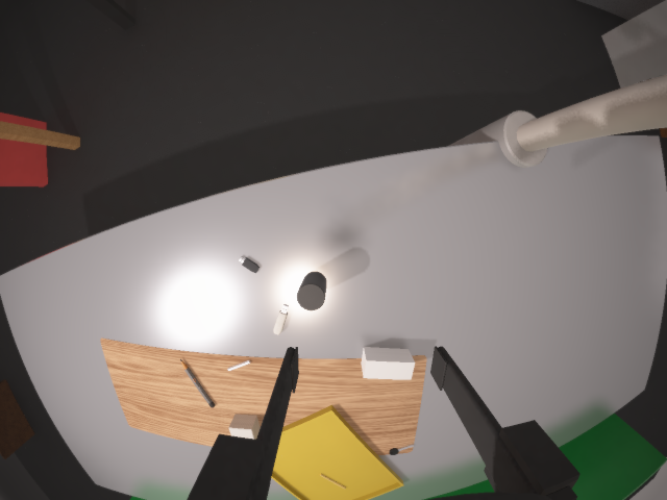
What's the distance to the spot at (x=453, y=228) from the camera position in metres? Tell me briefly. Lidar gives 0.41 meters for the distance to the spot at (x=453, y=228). From what you told me, 0.41 meters.
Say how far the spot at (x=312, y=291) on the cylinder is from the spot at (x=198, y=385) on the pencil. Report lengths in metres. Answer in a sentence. I get 0.296 meters.
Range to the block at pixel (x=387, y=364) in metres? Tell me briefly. 0.393 meters.
